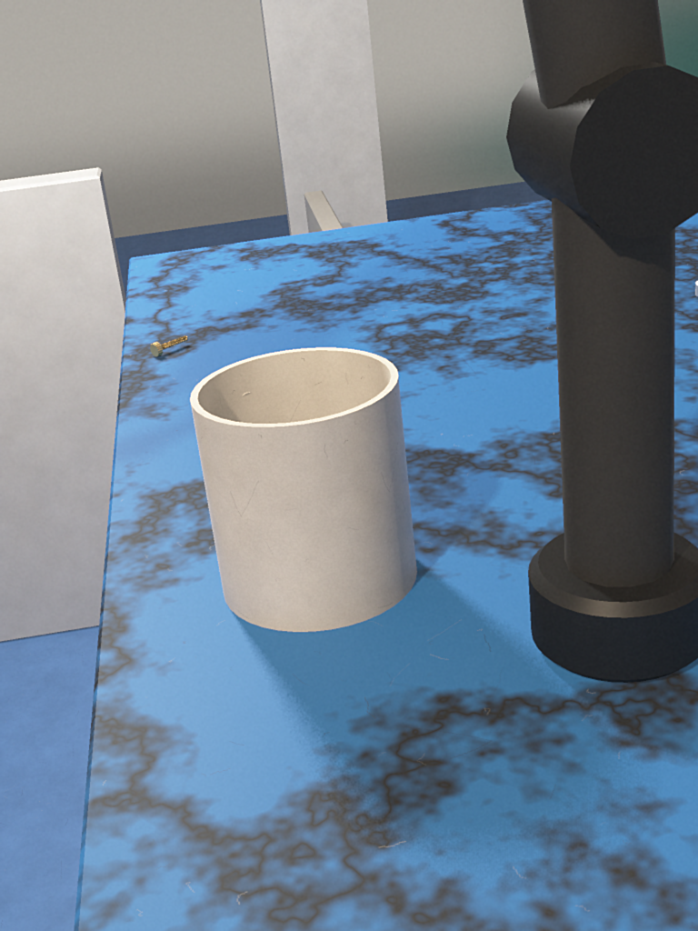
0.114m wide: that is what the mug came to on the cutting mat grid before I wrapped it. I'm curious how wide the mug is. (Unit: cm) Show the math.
Real size ≈ 11.4 cm (as stated)
Answer: 11.4 cm
